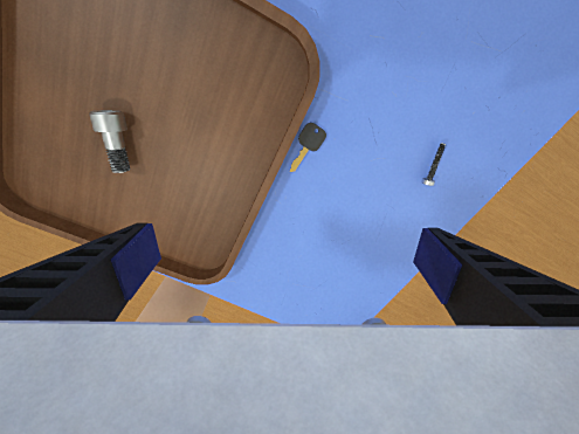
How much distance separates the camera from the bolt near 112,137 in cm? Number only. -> 22
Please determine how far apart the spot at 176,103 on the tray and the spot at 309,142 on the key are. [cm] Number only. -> 12
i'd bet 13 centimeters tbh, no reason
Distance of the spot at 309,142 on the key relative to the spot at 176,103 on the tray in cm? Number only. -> 12
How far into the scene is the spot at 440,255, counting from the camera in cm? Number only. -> 9
